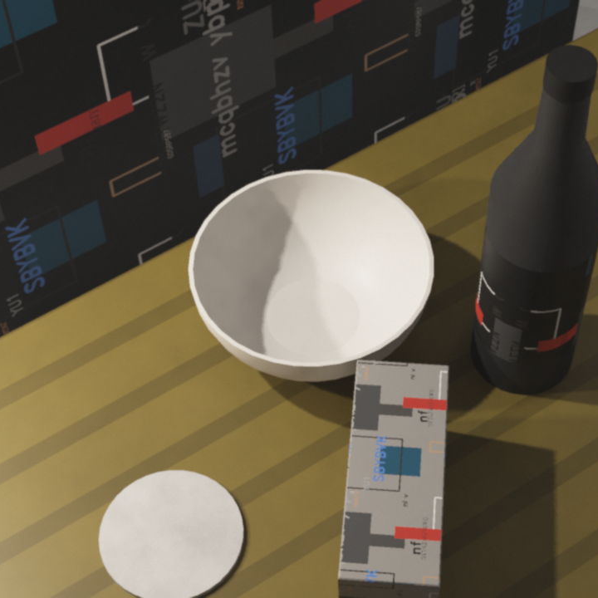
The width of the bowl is 6.9 in.
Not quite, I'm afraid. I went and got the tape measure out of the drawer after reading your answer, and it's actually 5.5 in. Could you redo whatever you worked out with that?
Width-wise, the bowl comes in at 5.5 in.
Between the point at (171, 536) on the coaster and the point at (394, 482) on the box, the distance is 5.4 in.
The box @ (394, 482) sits 28.7 in from the camera.
